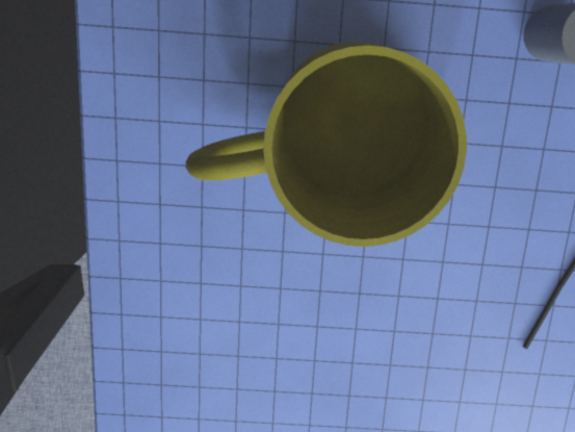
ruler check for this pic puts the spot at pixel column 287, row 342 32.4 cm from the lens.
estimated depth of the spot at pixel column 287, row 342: 32.4 cm
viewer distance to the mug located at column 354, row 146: 28.5 cm
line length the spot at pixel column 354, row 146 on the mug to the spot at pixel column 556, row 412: 19.6 cm
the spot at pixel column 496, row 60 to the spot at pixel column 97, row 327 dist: 24.8 cm
